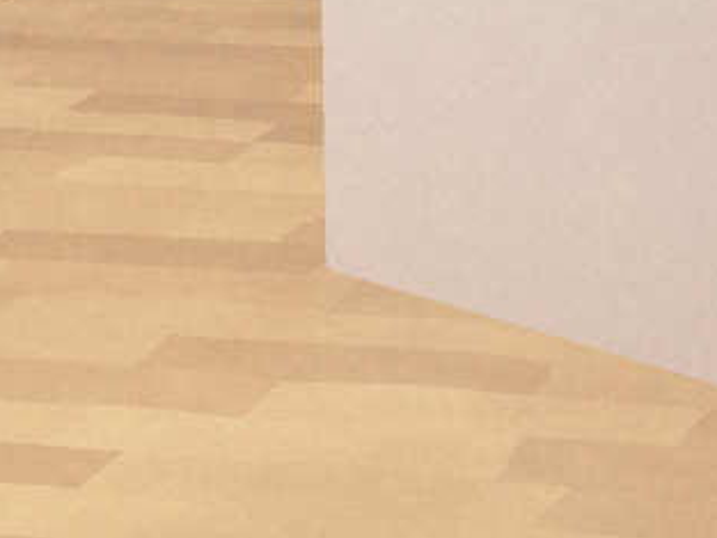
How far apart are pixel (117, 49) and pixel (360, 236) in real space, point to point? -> Approx. 23.1cm
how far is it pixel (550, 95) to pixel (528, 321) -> Approx. 4.2cm
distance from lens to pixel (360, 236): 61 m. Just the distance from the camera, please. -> I think there's been a mix-up: it looks like 61cm, not 61 m.
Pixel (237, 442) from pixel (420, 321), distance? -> Approx. 7.4cm
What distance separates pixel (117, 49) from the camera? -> Approx. 82.8cm
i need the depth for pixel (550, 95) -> Approx. 56.4cm
